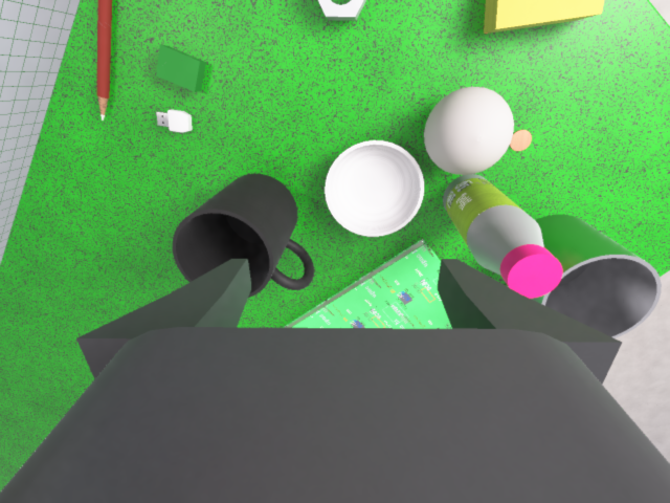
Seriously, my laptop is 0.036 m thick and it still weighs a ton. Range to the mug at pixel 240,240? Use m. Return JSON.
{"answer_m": 0.361}

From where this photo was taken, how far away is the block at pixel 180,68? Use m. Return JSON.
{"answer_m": 0.287}

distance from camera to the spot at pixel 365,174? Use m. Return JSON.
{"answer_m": 0.324}

